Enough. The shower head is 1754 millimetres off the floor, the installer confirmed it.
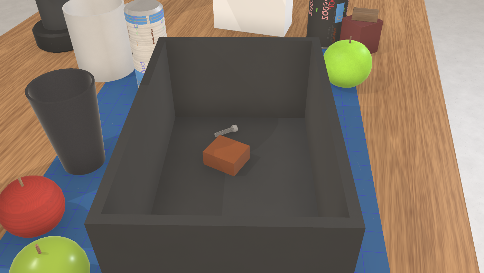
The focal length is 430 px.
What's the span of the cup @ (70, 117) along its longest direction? 124 millimetres.
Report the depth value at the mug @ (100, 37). 645 millimetres.
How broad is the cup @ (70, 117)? 64 millimetres.
